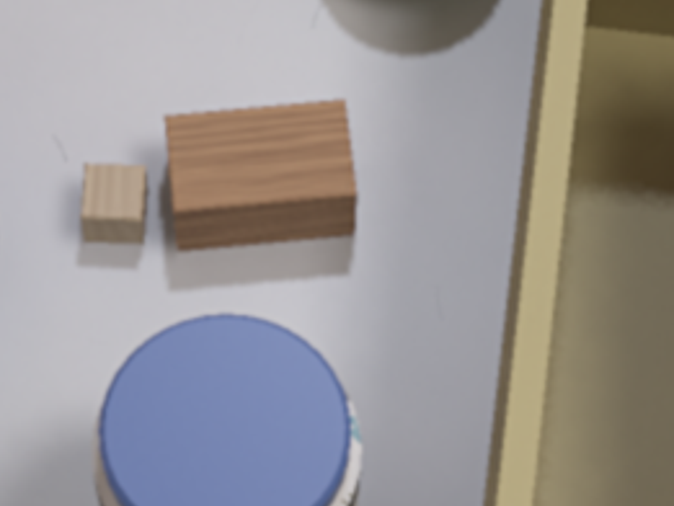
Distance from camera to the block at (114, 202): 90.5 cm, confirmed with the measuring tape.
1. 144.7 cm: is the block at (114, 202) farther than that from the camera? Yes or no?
No
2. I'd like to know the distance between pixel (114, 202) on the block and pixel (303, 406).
14.7 cm
